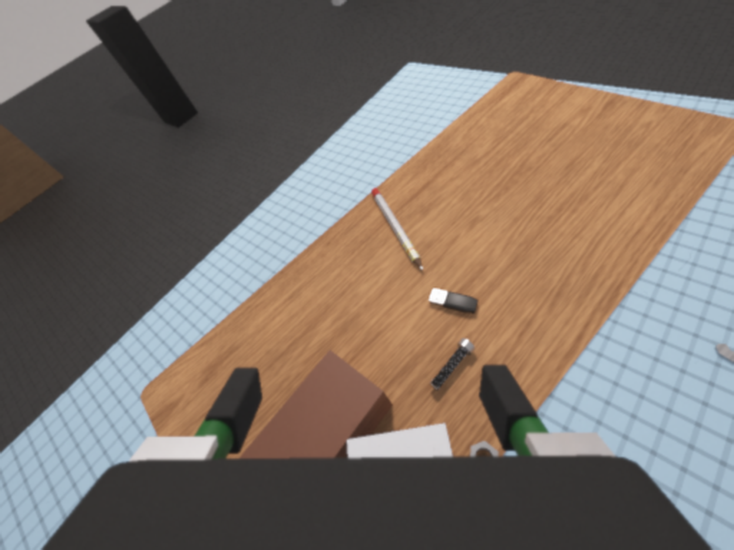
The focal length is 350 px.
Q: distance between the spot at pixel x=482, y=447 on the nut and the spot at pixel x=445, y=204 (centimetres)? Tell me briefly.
Approximately 22.1 cm.
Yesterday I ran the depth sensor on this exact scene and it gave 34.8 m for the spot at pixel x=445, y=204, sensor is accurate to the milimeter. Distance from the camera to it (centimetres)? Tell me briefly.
I think there's been a mix-up: it looks like 34.8 cm, not 34.8 m.
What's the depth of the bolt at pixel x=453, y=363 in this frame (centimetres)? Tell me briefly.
Roughly 25 cm.
